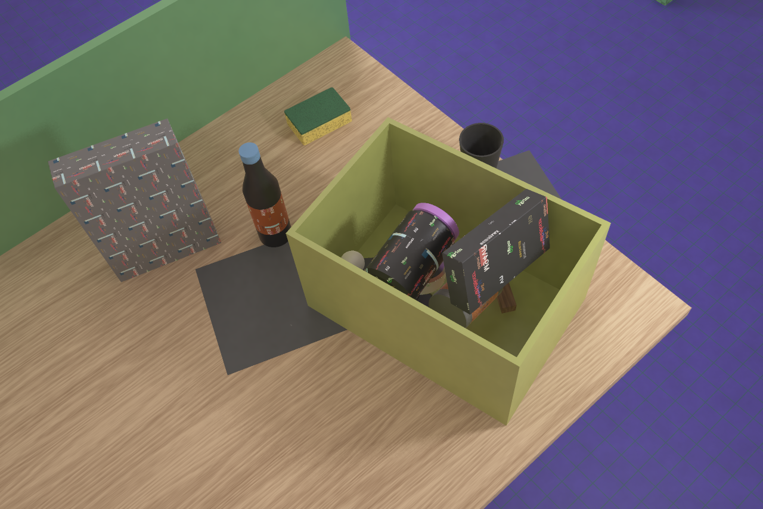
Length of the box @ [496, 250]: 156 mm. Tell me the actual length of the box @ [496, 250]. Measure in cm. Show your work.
Real size = 15.6 cm (as stated)
Answer: 15.6 cm
